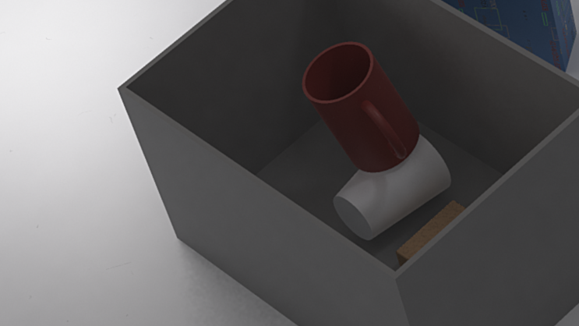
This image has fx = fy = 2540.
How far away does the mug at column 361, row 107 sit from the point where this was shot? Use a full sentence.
The range from the camera to the mug at column 361, row 107 is 7.7 ft.
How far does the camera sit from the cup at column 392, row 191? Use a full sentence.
The depth of the cup at column 392, row 191 is 8 ft.
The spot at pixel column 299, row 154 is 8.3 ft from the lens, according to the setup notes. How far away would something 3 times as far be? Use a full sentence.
That comes to 24.9 ft.
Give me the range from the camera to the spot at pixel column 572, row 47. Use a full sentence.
The depth of the spot at pixel column 572, row 47 is 8.3 ft.
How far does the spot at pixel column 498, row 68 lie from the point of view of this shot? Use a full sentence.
The depth of the spot at pixel column 498, row 68 is 7.6 ft.
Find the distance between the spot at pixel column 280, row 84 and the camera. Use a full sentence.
The spot at pixel column 280, row 84 sits 8.2 ft from the camera.
